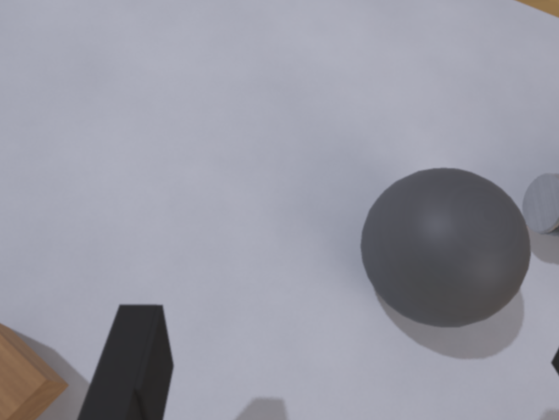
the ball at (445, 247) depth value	14 cm.
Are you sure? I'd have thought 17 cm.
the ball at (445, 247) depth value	14 cm.
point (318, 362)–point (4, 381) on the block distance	10.1 cm.
